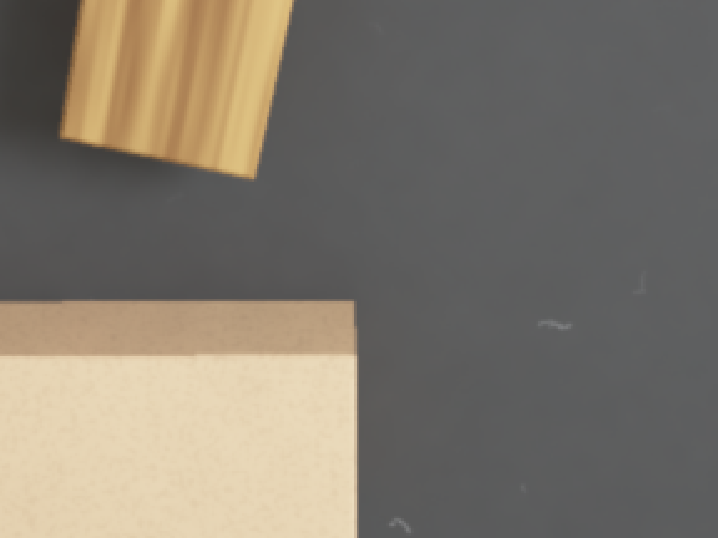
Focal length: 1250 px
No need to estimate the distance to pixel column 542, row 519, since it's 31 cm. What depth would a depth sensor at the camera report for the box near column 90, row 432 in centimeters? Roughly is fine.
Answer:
26
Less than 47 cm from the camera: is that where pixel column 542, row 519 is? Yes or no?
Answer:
yes
